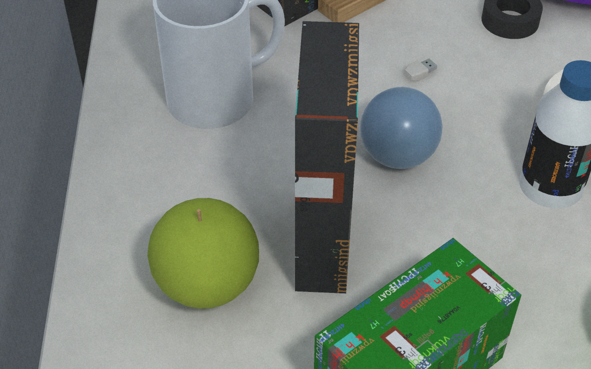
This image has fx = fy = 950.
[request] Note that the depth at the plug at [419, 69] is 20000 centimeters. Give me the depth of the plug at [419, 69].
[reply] About 85.4 centimeters, going by the photo. Is 20000 centimeters a typo?
